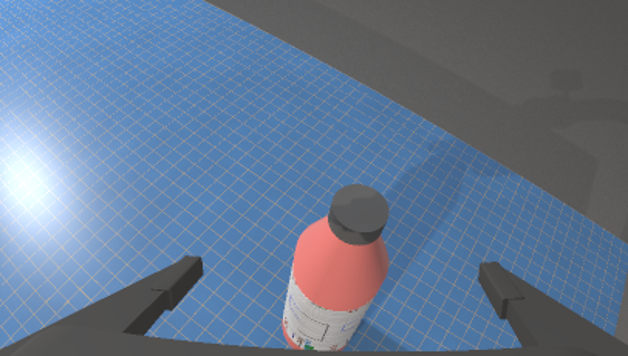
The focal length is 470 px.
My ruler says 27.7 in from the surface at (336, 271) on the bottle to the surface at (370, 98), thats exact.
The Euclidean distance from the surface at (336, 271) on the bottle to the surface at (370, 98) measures 27.7 in.
